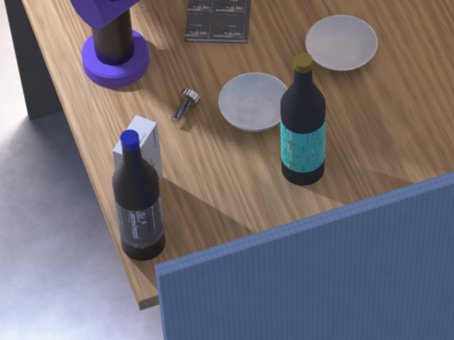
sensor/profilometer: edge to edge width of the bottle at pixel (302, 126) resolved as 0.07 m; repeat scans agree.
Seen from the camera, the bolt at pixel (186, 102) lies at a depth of 2.95 m.
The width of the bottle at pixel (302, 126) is 0.07 m.
